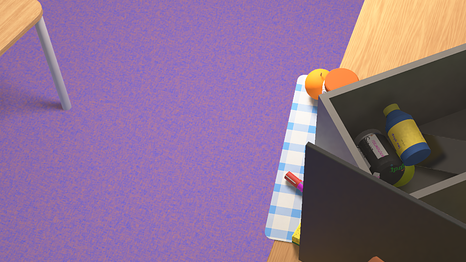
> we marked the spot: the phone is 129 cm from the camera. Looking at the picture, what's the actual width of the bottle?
roughly 4 cm
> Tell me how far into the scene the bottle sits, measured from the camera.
roughly 120 cm
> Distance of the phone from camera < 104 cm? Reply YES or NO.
NO
